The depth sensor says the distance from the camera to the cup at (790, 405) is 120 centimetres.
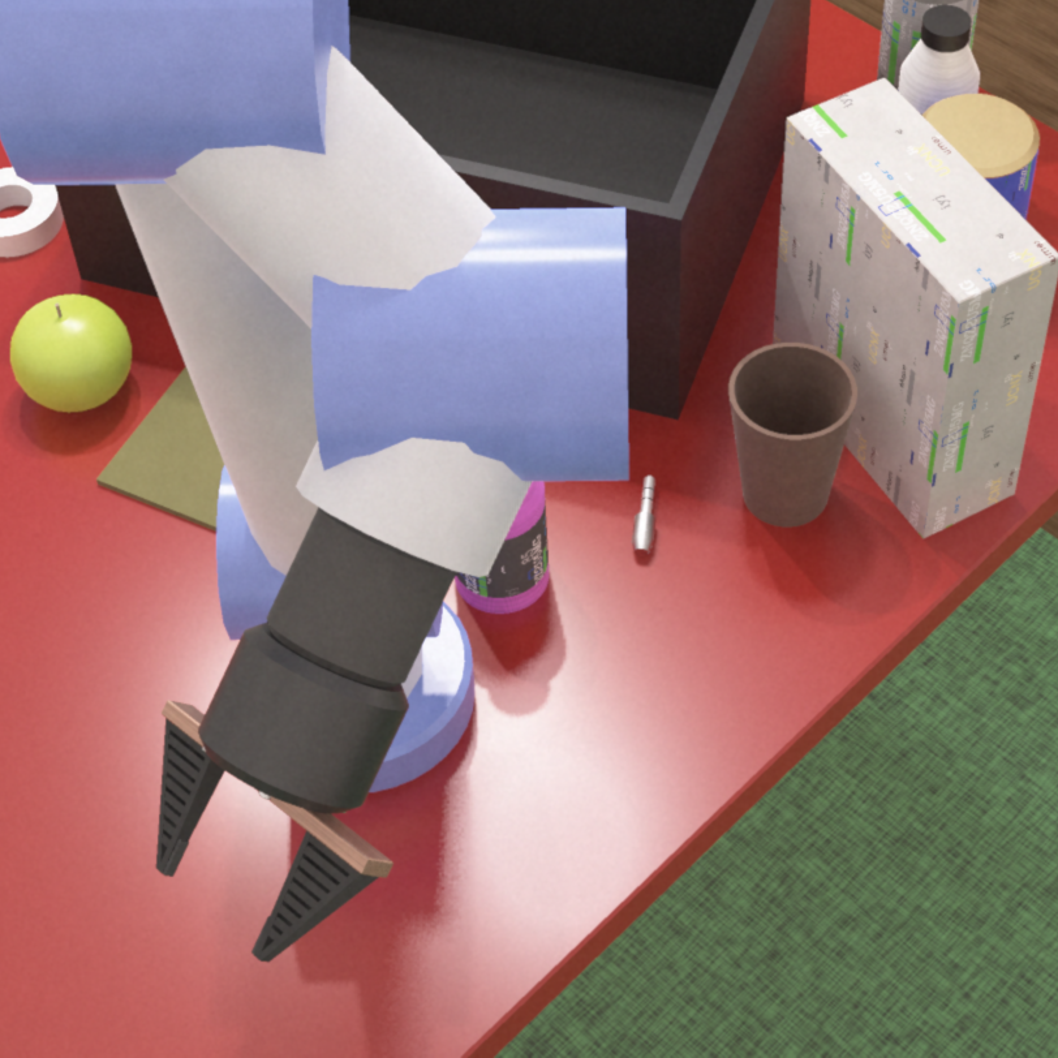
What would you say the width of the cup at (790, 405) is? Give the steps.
Depth ≈ 120.0 cm (your figure)
Edge pixels: (735, 434), (846, 434)
Size in pixels = 846 - 735 = 111 px
Focal length ≈ 2250 px
True size = depth · size in pixels / focal length = 120.0 · 111 / 2250 = 5.9 cm
